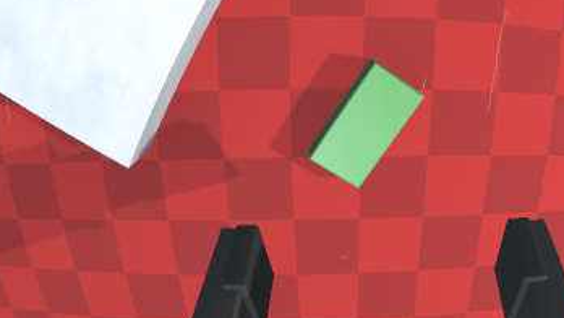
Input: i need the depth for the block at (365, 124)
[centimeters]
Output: 17.3
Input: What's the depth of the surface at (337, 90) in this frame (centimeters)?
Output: 18.4
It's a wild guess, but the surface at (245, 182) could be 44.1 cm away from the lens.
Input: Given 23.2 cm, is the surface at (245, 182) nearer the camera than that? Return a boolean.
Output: true
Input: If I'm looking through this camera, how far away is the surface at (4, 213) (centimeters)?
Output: 21.5
